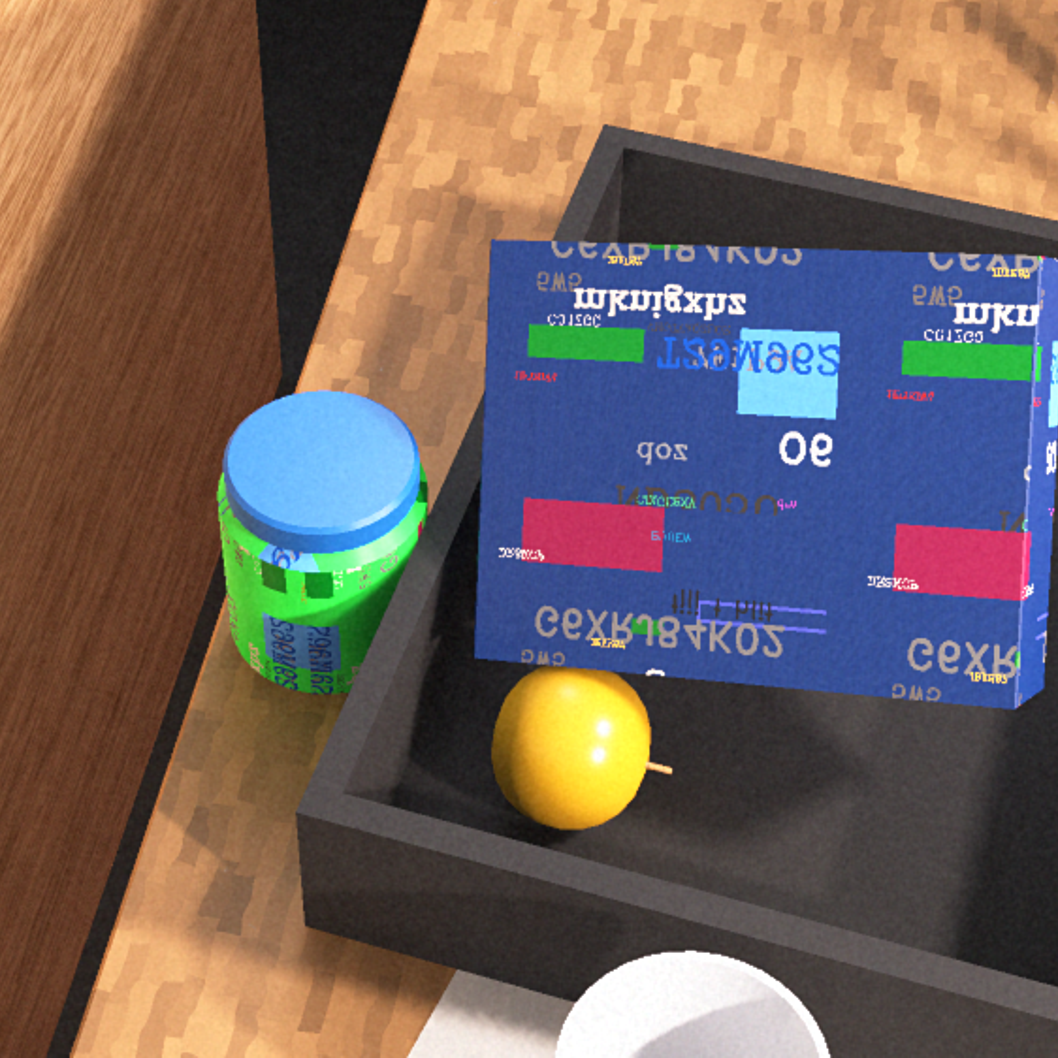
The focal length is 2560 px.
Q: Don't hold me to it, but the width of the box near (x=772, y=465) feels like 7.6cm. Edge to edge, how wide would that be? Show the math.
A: Depth ≈ 94.9 cm
Edge pixels: (482, 452), (1053, 484)
Size in the image = √((1053 - 482)² + (484 - 452)²) = 572 px
Physical size = depth × size in the image / focal length = 94.9 × 572 / 2560 = 21.2 cm
